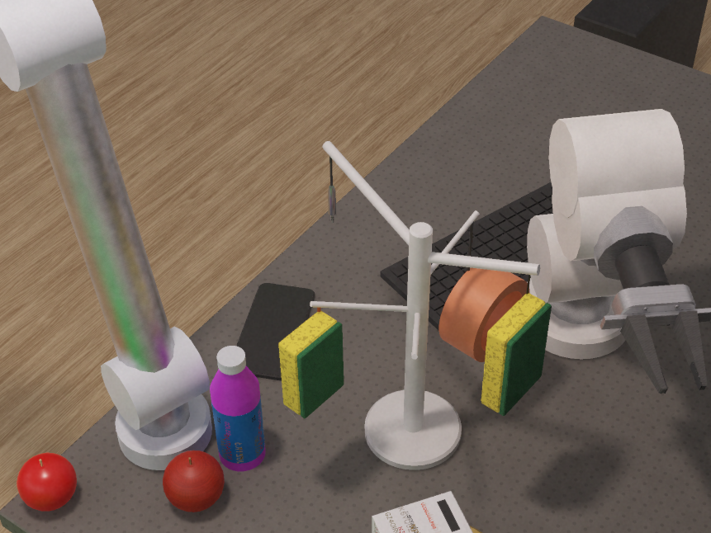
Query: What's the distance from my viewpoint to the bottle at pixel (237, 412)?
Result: 130 centimeters
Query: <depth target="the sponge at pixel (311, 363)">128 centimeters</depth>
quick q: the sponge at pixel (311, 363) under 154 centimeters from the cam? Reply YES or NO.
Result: YES
